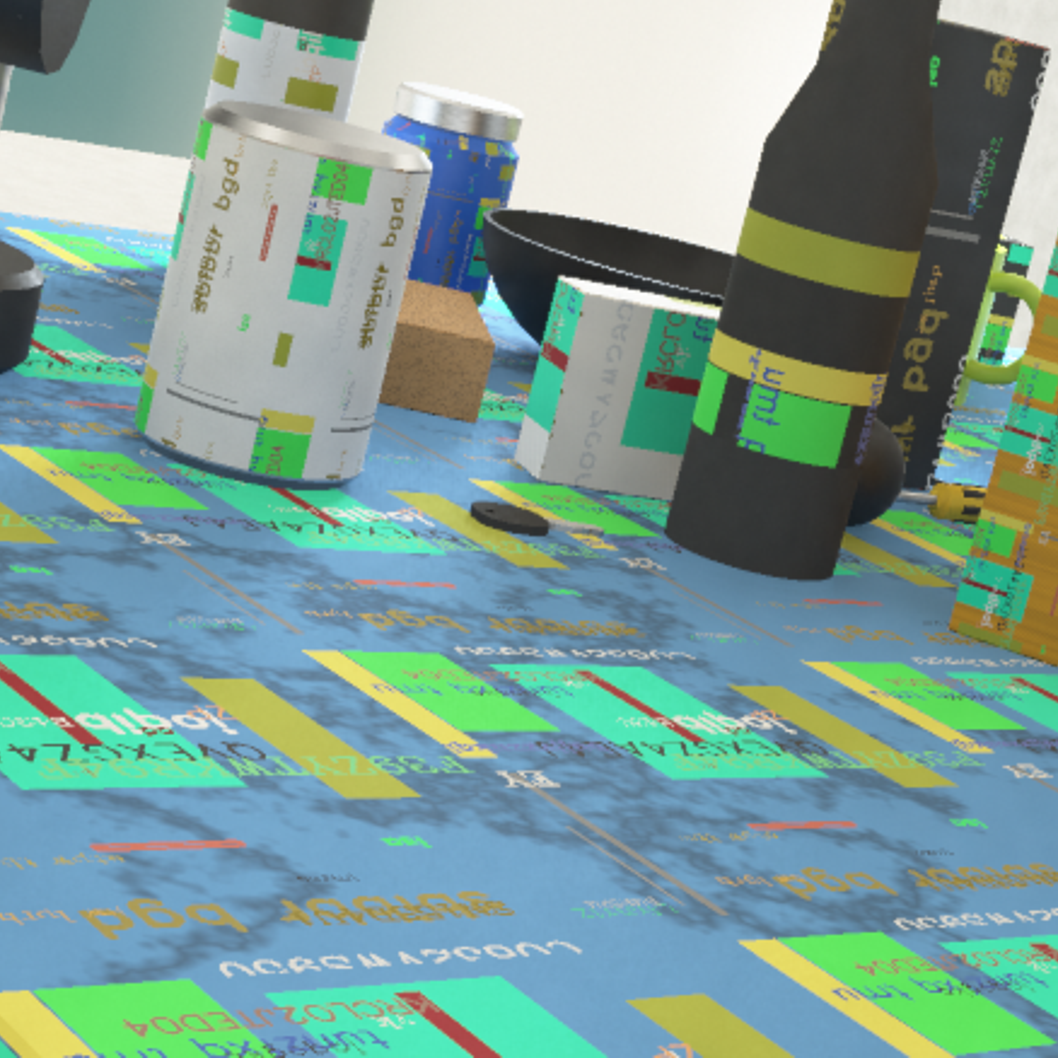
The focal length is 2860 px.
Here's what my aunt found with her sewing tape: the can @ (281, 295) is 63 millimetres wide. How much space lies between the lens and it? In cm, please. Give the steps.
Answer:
Actual size: about 6.3 cm (from the question)
Opposite edges: (168, 272), (394, 325)
Size in pixels = sqrt((394 - 168)^2 + (325 - 272)^2) = 232 px
Distance from the camera = focal length * actual size / size in pixels = 2860 * 6.3 / 232 = 77.7 cm
